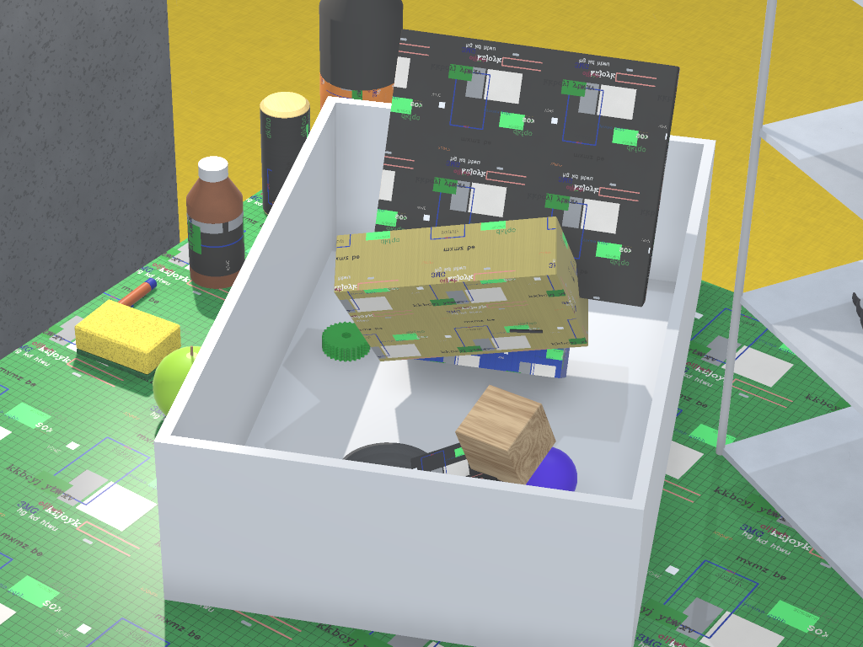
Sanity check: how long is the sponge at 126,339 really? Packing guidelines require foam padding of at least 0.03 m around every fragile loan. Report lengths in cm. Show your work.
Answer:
Depth ≈ 217.3 cm
Edge pixels: (81, 321), (168, 354)
Apparent span = √((168 - 81)² + (354 - 321)²) = 93 px
Focal length ≈ 2220 px
Actual span = depth · apparent span / focal length = 217.3 · 93 / 2220 = 9.1 cm
